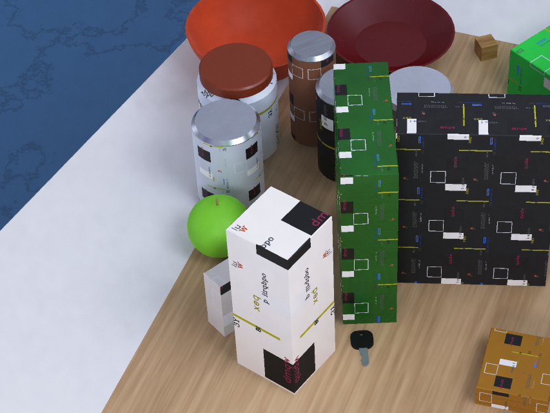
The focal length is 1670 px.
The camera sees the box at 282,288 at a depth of 1.55 meters.
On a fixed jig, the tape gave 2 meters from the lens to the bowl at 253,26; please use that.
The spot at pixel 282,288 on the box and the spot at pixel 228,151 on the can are 0.25 meters apart.
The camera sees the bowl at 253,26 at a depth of 2 meters.
